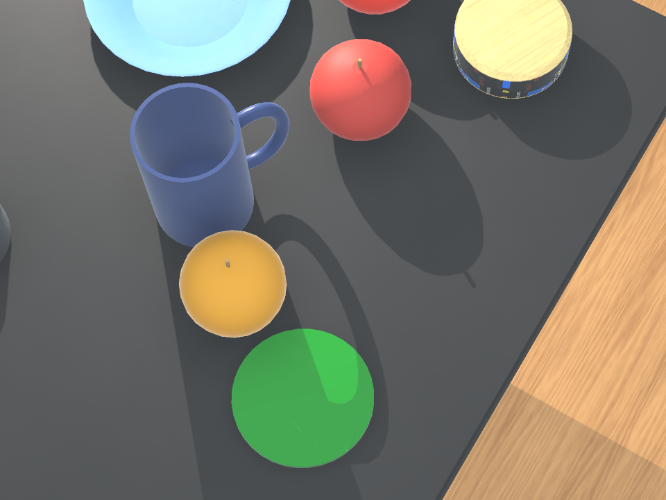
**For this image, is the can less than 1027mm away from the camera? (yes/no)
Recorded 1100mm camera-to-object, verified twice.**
No.

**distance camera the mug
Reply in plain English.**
1091mm.

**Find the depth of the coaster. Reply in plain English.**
The depth is 1037mm.

